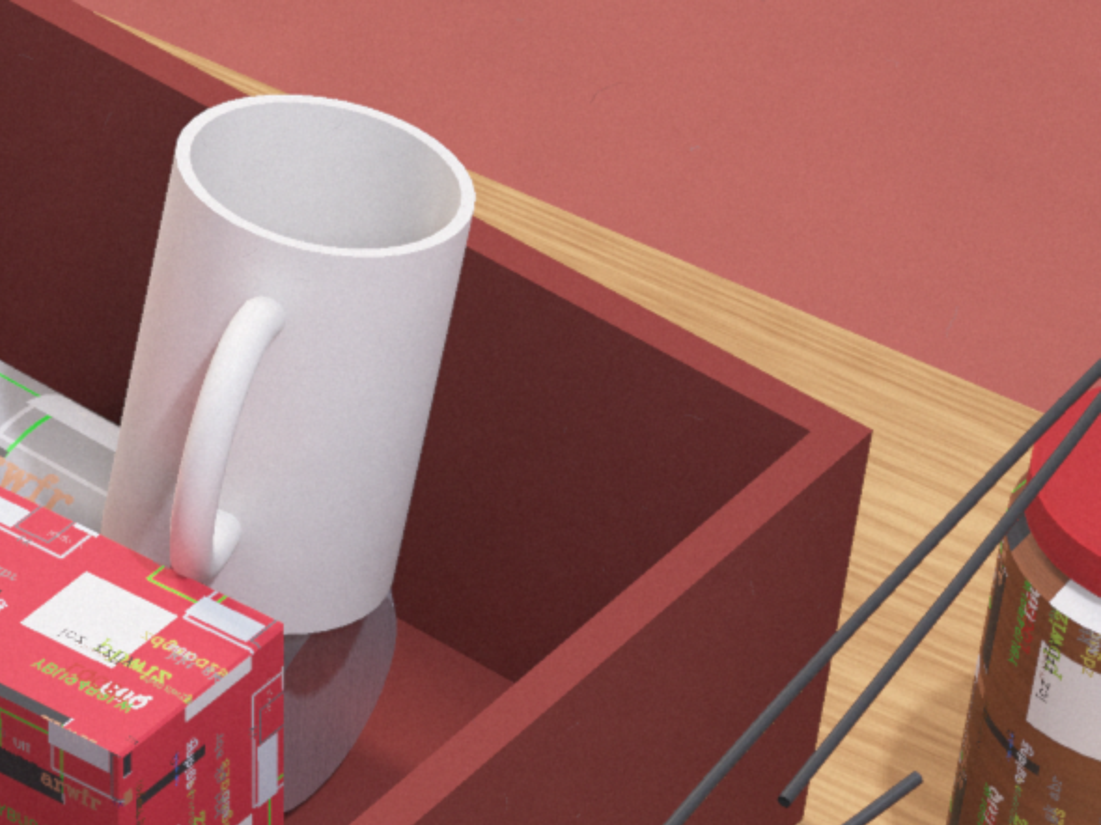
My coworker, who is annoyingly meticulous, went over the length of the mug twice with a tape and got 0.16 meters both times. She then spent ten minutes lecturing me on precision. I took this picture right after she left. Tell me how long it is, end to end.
It's 0.16 meters long.

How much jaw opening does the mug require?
0.09 meters wide.

